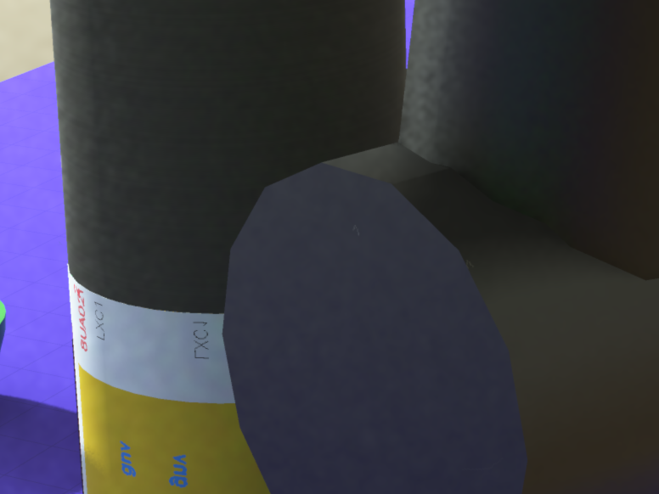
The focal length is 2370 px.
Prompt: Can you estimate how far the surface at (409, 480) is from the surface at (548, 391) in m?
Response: about 0.043 m

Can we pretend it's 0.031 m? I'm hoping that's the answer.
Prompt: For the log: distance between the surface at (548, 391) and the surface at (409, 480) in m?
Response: about 0.043 m

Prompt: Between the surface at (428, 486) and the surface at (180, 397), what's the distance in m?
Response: about 0.111 m

